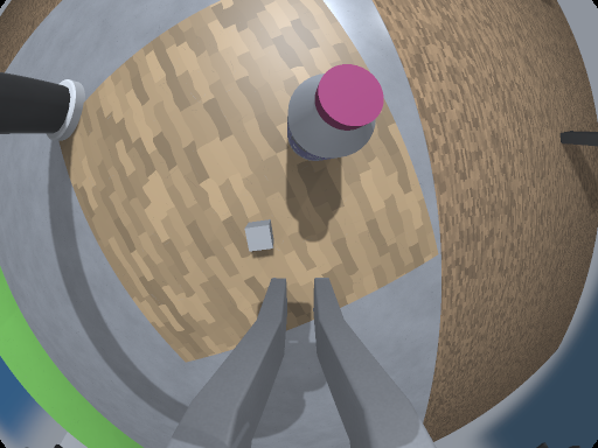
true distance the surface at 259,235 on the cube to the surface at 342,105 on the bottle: 6 in.
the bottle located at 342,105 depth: 3 in.
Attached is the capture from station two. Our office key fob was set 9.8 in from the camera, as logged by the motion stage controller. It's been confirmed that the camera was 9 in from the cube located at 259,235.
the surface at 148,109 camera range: 8 in.
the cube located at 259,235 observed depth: 9 in.
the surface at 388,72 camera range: 9 in.
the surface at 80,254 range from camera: 10 in.
